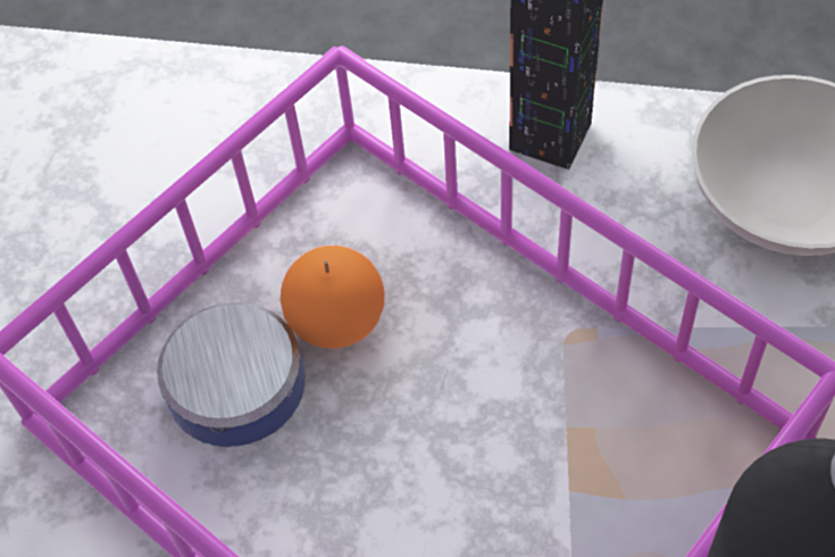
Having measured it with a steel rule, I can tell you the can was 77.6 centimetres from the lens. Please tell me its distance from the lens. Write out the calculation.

Distance ≈ 77.6 cm (from the question)
There's nothing to calculate: the depth is 77.6 cm.
